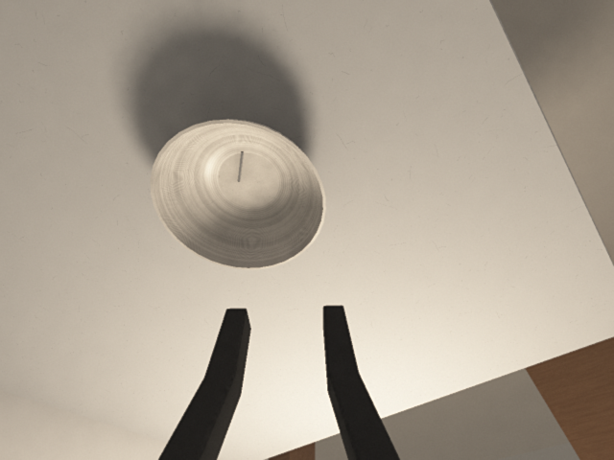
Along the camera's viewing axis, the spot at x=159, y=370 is 62 centimetres out.
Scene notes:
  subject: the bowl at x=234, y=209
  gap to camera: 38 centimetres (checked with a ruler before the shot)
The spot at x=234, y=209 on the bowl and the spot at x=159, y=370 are 46 centimetres apart.
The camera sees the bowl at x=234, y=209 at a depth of 38 centimetres.
